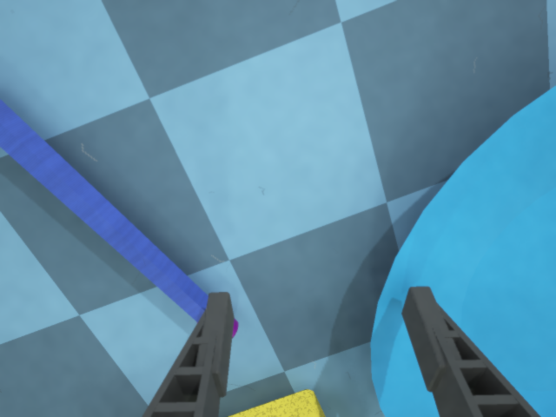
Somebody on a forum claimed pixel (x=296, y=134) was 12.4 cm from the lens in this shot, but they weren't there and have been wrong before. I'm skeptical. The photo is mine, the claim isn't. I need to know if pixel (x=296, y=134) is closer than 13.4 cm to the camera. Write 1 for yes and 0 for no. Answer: 1
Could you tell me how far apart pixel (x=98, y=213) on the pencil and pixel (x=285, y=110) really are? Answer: ~6.4 cm
